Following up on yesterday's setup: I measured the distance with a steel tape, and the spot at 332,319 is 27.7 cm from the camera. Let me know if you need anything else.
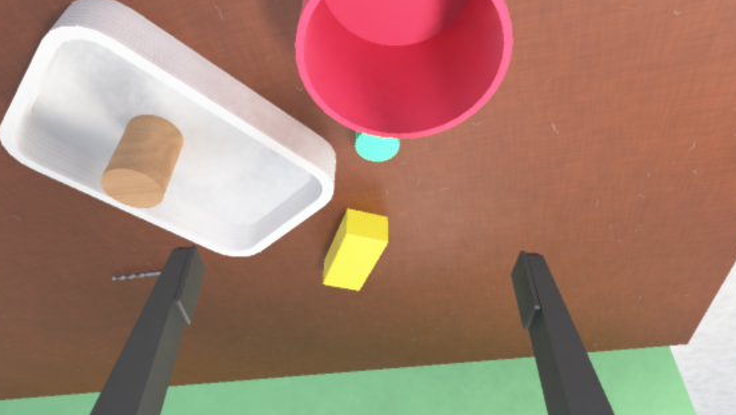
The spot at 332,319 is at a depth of 27.7 cm.
